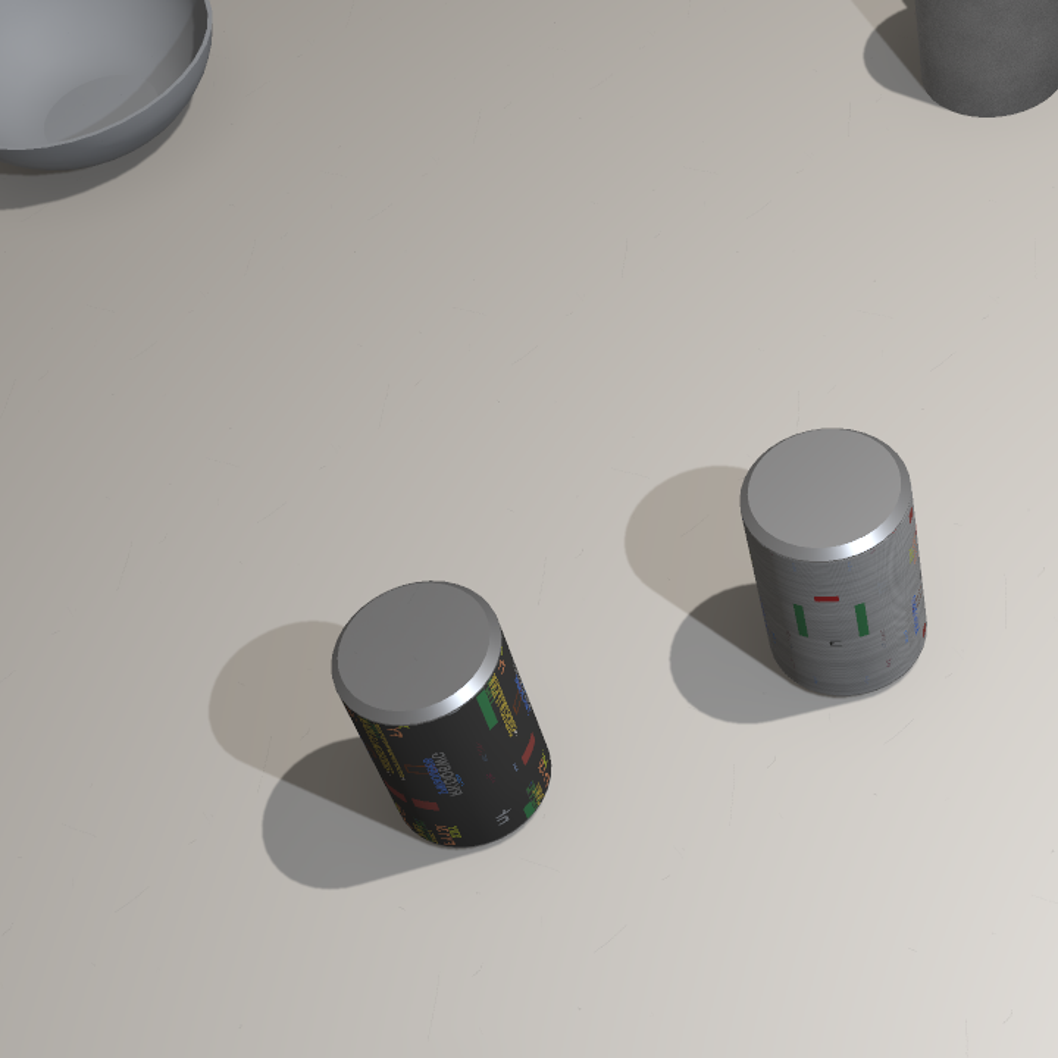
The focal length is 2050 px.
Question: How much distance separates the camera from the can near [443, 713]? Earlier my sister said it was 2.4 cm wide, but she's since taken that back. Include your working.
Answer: True size ≈ 7.1 cm
Endpoints: (365, 746), (522, 683)
Apparent size = √((522 − 365)² + (746 − 683)²) = 169 px
Depth = focal length × true size ÷ apparent size = 2050 × 7.1 ÷ 169 = 86.1 cm
